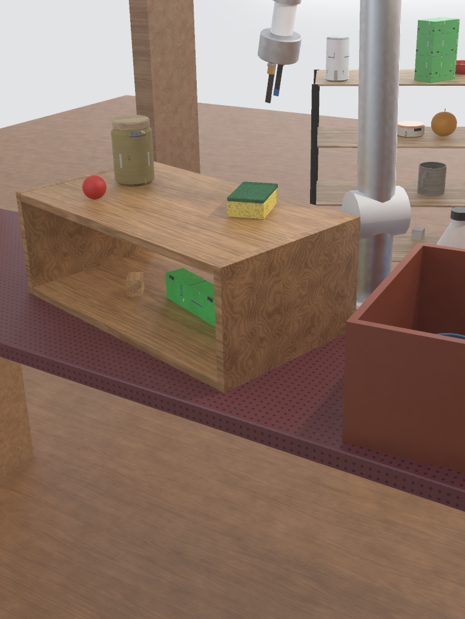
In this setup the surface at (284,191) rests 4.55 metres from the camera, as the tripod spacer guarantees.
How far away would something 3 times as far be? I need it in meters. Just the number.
13.65
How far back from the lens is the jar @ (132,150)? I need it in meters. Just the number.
1.45
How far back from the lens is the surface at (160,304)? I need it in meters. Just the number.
1.46
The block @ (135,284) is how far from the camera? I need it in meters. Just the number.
1.48
